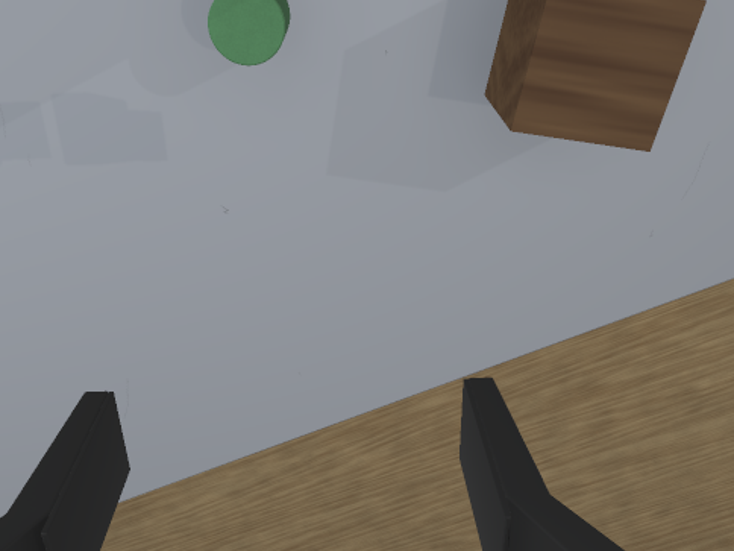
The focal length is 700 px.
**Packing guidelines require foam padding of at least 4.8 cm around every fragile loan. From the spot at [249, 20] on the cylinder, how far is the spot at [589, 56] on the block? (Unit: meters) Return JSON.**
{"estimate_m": 0.113}

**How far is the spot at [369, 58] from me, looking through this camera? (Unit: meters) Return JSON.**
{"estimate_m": 0.272}

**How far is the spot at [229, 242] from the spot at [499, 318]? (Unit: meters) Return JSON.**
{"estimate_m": 0.131}

